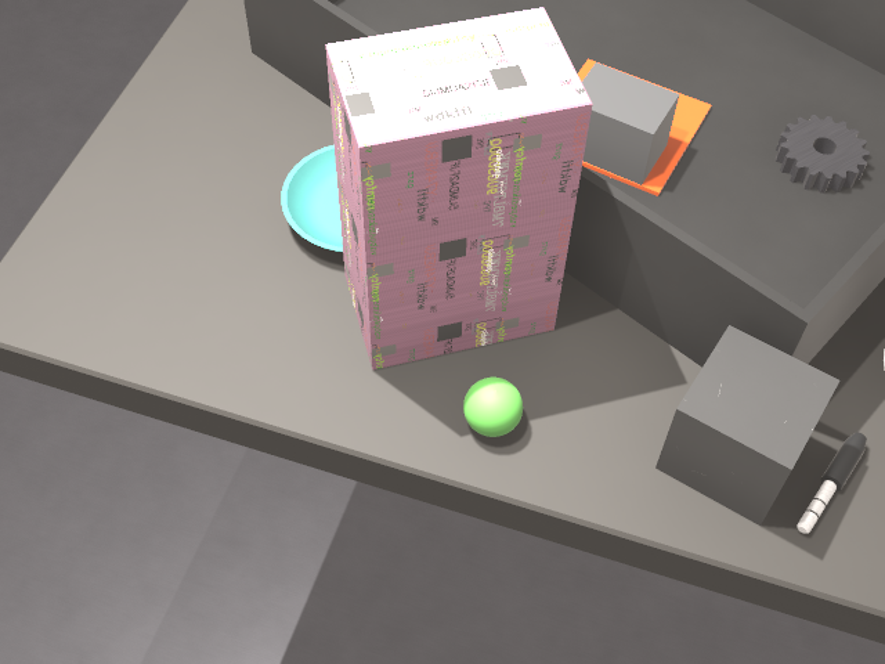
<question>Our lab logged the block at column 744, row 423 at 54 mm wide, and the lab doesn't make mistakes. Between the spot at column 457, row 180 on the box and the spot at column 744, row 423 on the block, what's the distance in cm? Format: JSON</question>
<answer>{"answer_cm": 16.3}</answer>
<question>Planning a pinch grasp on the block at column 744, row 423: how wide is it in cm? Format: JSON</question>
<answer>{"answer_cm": 5.4}</answer>
